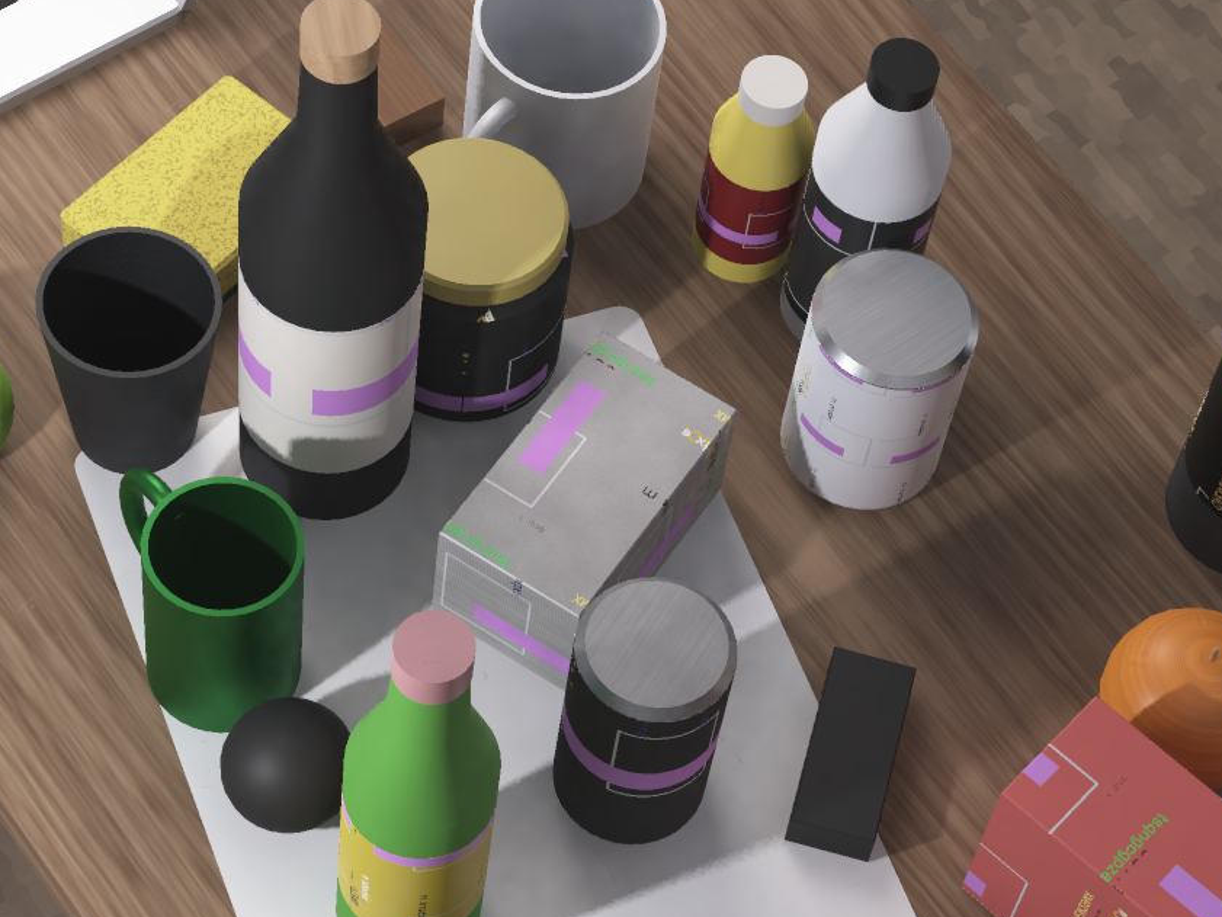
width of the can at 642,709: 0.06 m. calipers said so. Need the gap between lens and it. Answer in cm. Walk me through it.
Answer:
Real span = 6.0 cm (as stated)
Edge pixels: (566, 691), (720, 730)
Span in the image = √((720 - 566)² + (730 - 691)²) = 159 px
Focal length ≈ 3450 px
Distance = focal length × real span / span in the image = 3450 × 6.0 / 159 = 130.2 cm
